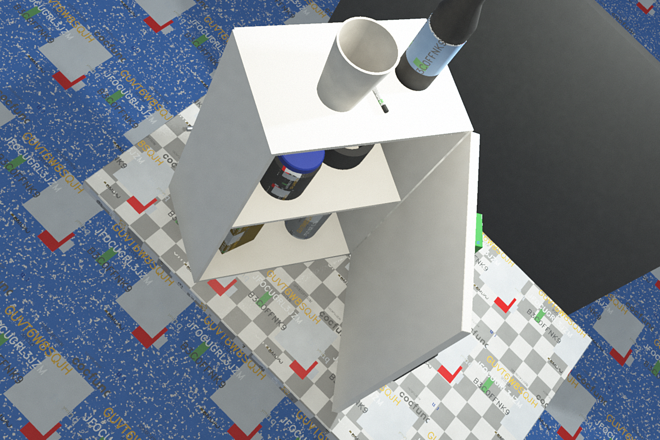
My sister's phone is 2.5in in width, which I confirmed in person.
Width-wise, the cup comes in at 3.1in.
